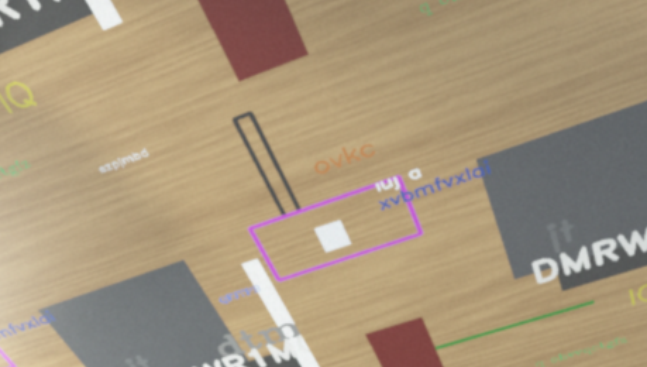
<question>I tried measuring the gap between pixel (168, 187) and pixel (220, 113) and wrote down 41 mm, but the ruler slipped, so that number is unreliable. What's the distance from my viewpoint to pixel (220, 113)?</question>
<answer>457 mm</answer>
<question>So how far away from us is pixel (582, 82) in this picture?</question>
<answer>466 mm</answer>
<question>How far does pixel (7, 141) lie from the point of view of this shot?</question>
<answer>455 mm</answer>
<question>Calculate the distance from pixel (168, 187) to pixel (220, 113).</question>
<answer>57 mm</answer>
